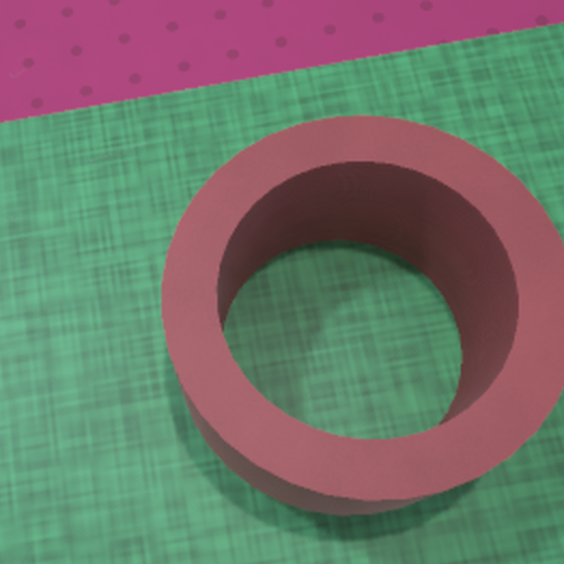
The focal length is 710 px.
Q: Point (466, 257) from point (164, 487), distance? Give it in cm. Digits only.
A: 11.2
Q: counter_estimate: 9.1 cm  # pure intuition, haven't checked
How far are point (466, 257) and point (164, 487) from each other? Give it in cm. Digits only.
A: 11.2
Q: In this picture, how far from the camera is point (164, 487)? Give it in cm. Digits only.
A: 20.9
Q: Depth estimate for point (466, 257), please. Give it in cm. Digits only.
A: 21.3
